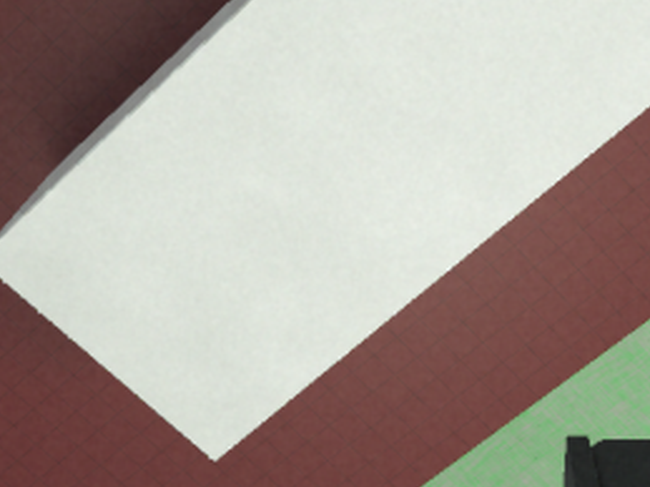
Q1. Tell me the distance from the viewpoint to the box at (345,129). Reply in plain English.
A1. Estimated at 373 mm.

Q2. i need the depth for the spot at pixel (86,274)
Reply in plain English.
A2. The camera is 404 mm from the spot at pixel (86,274).

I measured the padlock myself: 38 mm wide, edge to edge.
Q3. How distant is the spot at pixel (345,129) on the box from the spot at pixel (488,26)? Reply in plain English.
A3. They're about 56 mm apart.

